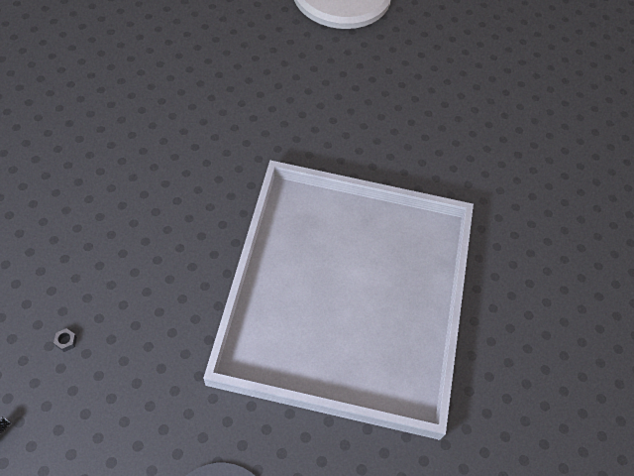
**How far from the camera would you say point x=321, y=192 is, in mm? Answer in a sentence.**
It's 678 mm away.

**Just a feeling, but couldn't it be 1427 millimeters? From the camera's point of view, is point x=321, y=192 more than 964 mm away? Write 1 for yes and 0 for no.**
0

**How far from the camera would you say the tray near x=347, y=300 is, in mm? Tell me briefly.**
About 624 mm from the camera.

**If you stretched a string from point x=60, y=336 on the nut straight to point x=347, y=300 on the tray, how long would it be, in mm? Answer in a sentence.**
The distance is about 251 mm.

